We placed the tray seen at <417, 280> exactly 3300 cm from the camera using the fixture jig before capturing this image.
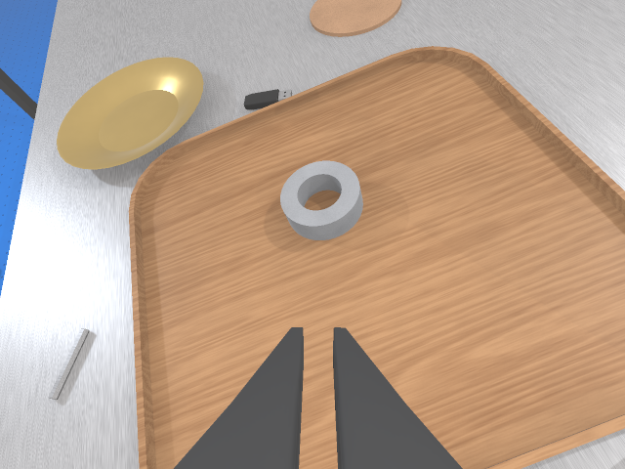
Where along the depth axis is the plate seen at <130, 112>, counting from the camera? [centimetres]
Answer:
41 cm.
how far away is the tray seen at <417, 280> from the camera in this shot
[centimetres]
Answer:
Roughly 24 cm. The 3300 cm figure must have the wrong number or unit.
